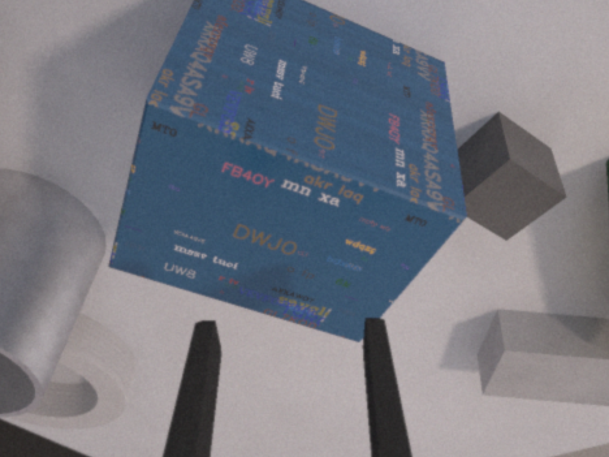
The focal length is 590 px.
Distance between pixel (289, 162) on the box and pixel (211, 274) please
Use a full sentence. The Euclidean distance from pixel (289, 162) on the box to pixel (211, 274) measures 50 millimeters.
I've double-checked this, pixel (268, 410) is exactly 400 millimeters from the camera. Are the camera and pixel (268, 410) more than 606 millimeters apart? No
